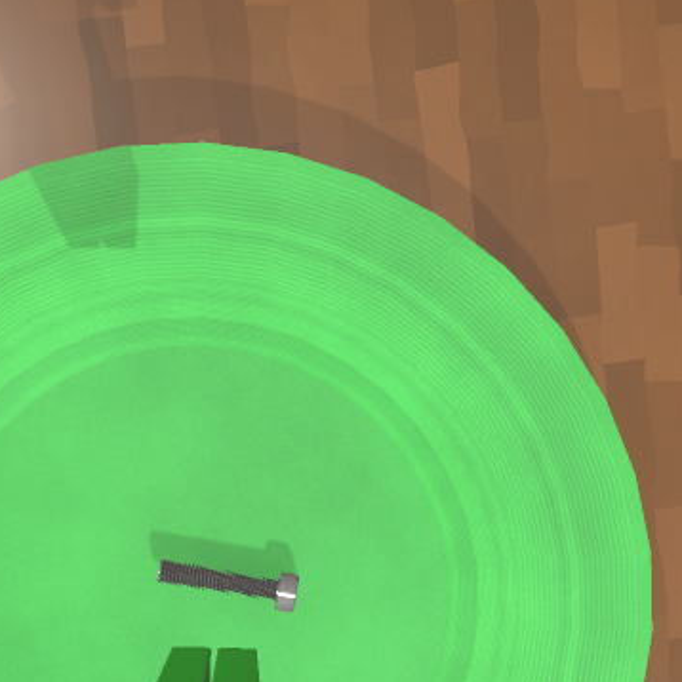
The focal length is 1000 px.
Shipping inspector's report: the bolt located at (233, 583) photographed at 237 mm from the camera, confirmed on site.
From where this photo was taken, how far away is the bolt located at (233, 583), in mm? 237
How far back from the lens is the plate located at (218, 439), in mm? 242
